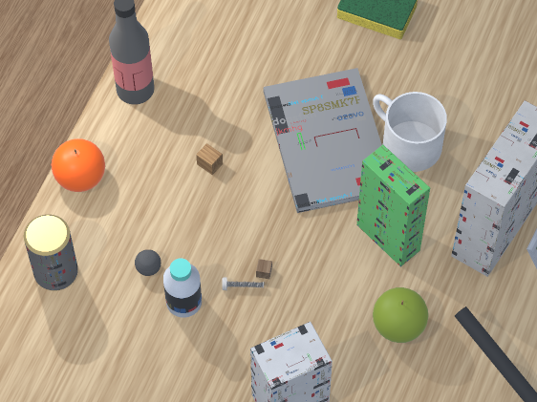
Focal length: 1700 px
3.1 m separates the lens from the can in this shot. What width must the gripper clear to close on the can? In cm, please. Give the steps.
Distance from the camera ≈ 310.0 cm (your figure)
Edges: (29, 257), (73, 247)
Apparent size = √((73 − 29)² + (257 − 247)²) = 45 px
True size = distance from the camera × apparent size / focal length = 310.0 × 45 / 1700 = 8.2 cm
